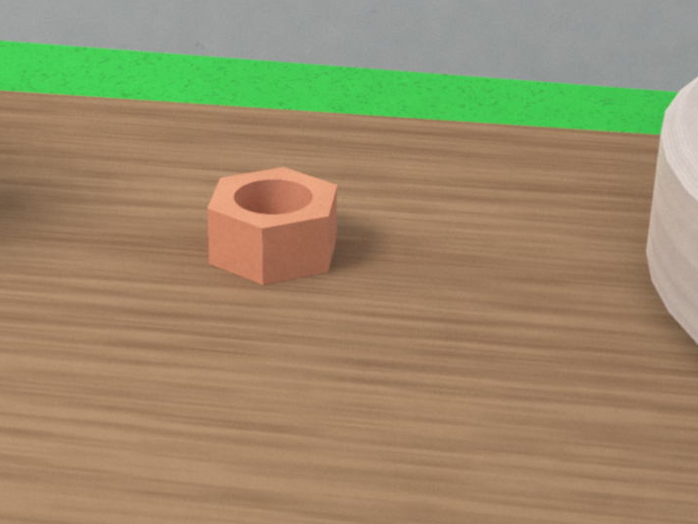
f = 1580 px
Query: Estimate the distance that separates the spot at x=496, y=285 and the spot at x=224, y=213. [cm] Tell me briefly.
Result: Approximately 5.9 cm.
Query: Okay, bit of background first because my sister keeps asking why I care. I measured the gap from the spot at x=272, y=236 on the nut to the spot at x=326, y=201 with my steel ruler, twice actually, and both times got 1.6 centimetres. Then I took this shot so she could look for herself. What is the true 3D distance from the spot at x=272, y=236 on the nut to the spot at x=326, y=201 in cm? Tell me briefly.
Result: According to the information above, 1.6 cm.
